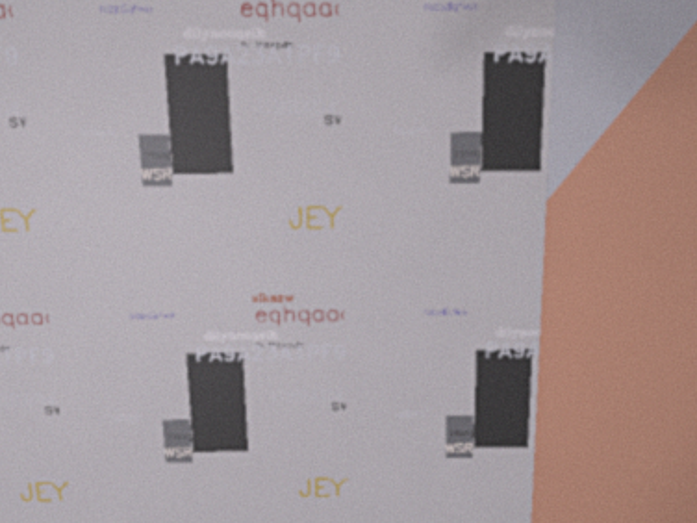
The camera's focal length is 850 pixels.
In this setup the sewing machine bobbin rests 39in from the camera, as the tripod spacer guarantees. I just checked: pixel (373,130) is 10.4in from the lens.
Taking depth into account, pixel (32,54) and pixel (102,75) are 0.8in apart.
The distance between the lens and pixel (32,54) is 10.3in.
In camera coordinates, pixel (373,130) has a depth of 10.4in.
